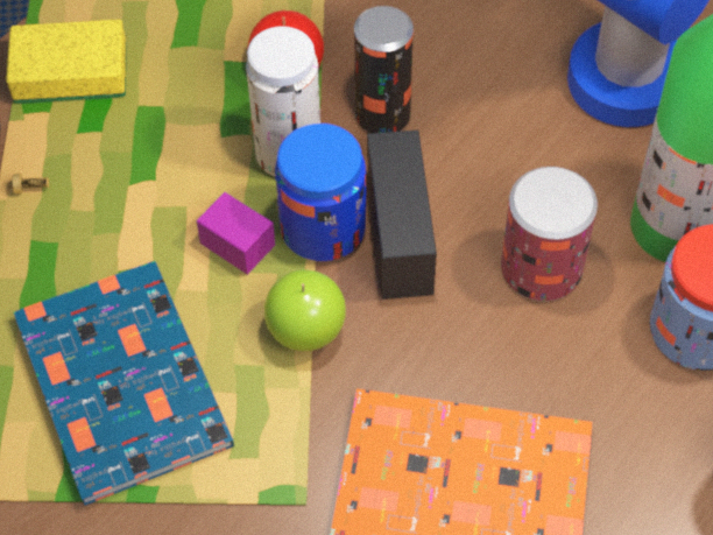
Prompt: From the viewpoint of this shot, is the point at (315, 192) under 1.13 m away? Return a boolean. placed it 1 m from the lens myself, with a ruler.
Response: true

